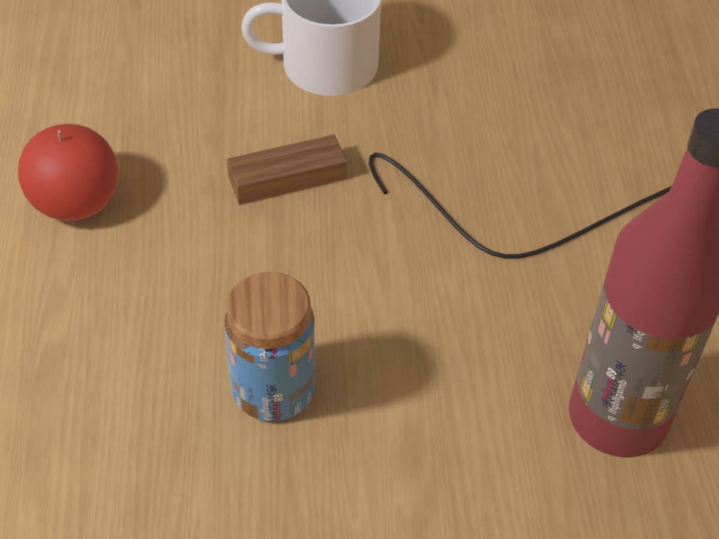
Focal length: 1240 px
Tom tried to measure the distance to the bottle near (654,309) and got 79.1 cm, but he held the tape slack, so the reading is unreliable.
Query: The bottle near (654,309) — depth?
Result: 76.6 cm, roughly.
